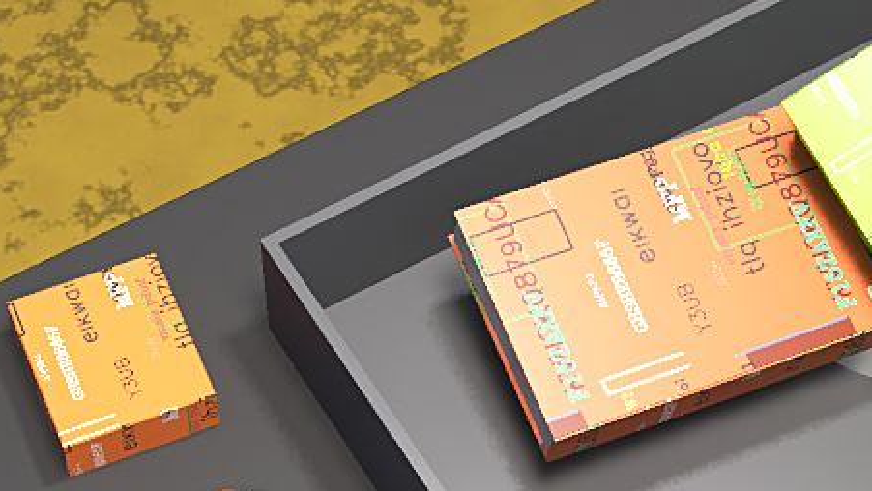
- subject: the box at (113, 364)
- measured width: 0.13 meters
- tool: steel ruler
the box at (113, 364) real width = 0.13 meters
